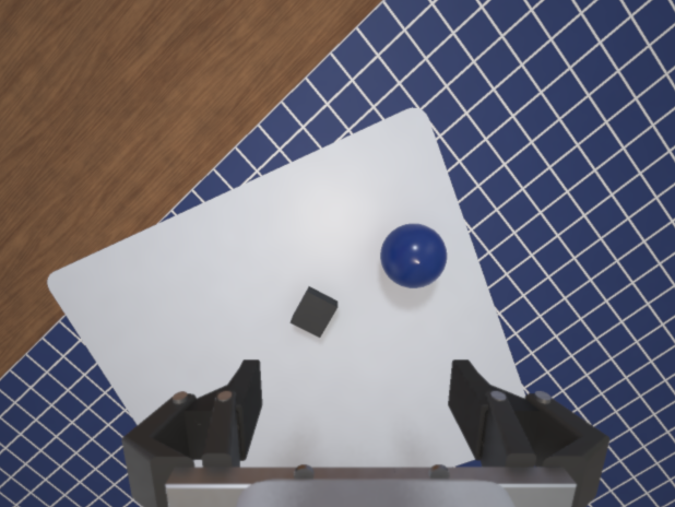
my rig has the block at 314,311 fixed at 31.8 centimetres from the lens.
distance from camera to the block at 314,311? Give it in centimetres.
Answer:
31.8
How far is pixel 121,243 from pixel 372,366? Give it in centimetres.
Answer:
28.9
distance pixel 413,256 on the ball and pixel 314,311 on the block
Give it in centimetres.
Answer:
11.4
